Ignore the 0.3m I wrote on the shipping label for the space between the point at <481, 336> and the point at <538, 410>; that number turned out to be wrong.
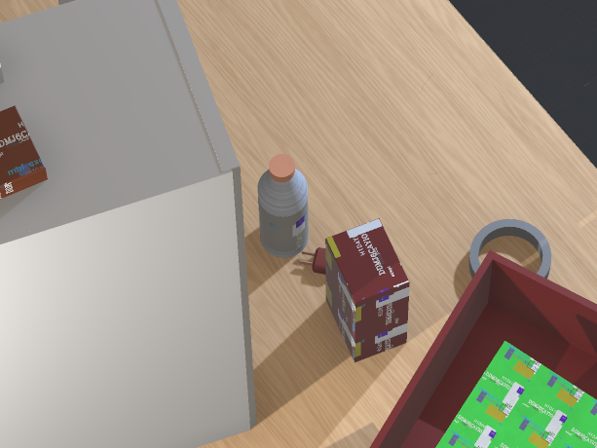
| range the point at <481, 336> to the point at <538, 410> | 0.19m |
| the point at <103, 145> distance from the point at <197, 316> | 0.31m |
